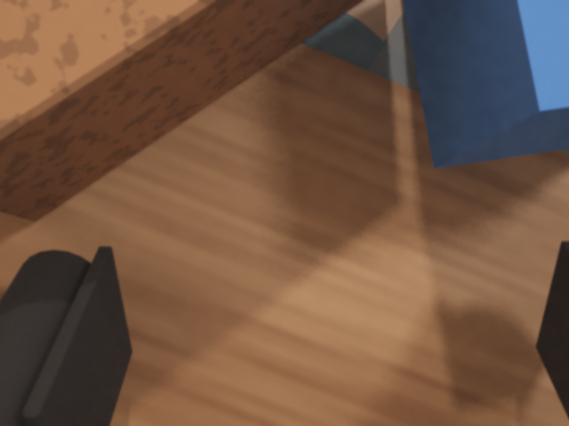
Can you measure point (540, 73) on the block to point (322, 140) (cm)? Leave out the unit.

4.8

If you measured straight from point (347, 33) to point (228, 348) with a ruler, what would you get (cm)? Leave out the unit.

6.4

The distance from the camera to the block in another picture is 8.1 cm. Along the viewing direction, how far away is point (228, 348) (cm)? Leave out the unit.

11.6

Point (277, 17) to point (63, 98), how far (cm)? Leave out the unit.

3.8

